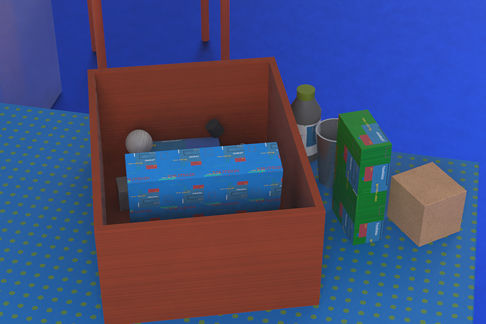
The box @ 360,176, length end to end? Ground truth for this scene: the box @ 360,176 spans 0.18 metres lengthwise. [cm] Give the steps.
Actual size ≈ 18.0 cm (as stated)
So the length is 18.0 cm.
